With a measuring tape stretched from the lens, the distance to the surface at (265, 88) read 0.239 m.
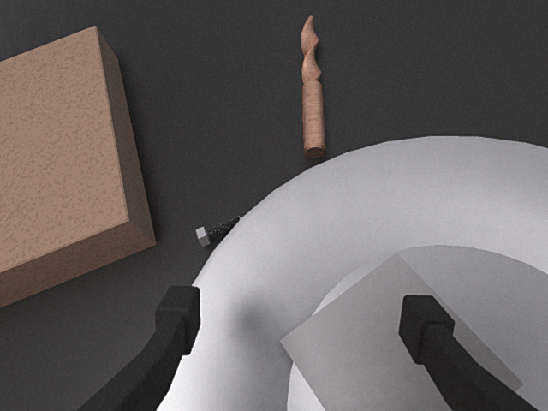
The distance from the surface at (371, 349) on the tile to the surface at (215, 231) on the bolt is 0.092 m.
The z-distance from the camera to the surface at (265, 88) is 0.239 m.
